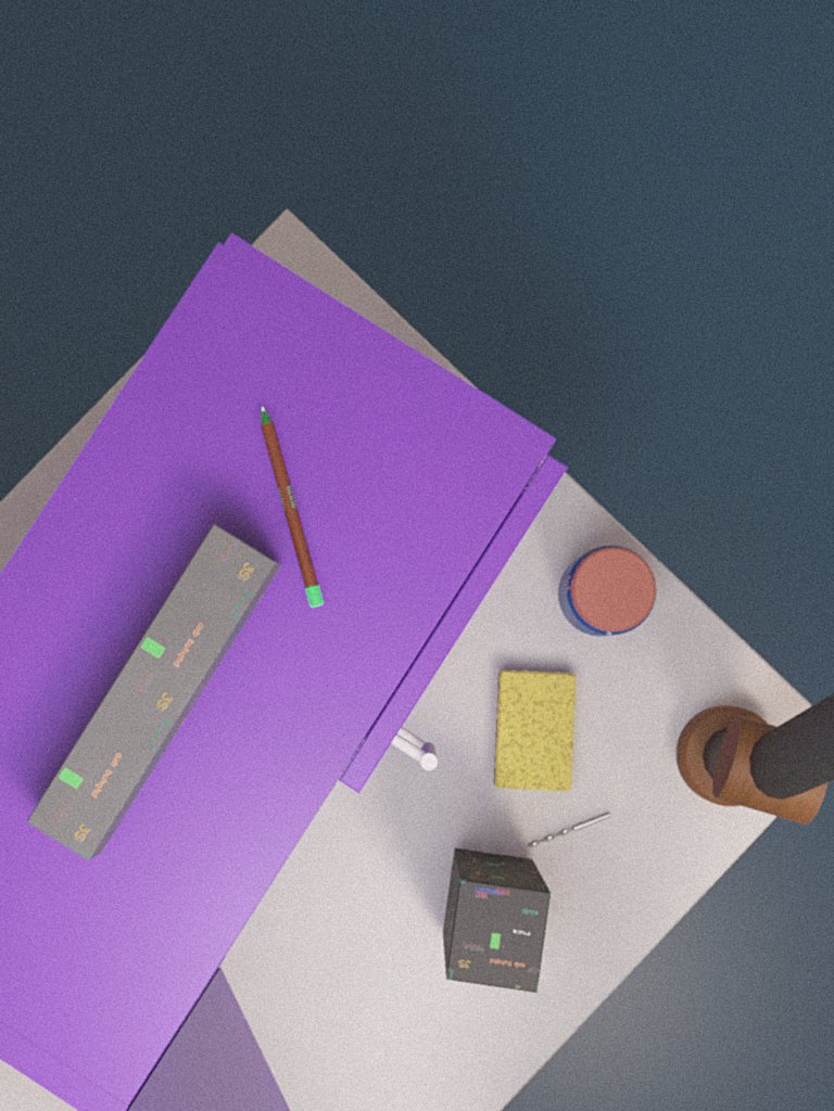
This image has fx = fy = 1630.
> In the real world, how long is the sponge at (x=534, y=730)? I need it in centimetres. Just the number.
9.8
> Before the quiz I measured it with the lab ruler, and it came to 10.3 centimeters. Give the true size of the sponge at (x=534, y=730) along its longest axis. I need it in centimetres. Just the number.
10.3
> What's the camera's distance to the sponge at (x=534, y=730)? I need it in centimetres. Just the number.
144
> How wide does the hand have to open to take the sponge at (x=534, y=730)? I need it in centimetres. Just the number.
6.7
